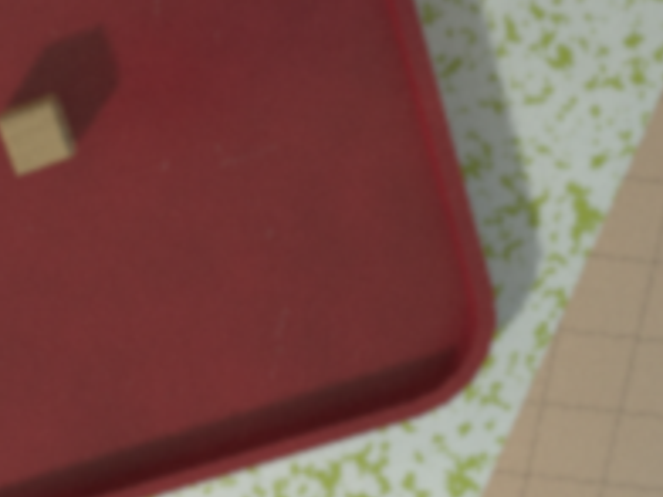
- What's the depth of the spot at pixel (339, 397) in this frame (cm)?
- 47.1 cm.
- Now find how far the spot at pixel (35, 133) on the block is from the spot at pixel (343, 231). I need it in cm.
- 11.9 cm.
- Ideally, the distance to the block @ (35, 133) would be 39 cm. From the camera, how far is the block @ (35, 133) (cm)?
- 40.9 cm.
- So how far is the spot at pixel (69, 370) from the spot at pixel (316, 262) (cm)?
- 10.1 cm.
